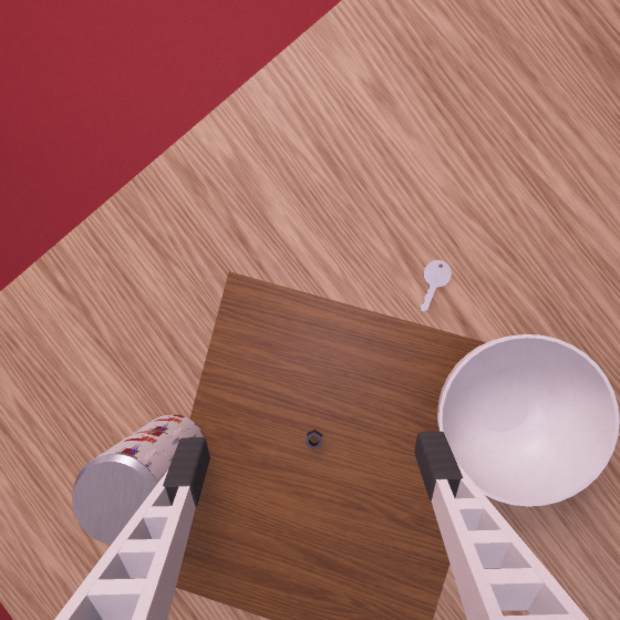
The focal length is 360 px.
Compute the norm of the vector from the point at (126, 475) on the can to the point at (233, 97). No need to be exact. Approx. 37 centimeters.
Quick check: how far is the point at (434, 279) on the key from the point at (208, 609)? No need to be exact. Approx. 43 centimeters.
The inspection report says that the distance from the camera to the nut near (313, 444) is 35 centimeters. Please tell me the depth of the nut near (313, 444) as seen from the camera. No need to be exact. 35 centimeters.
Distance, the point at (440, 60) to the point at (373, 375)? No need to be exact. Approx. 30 centimeters.
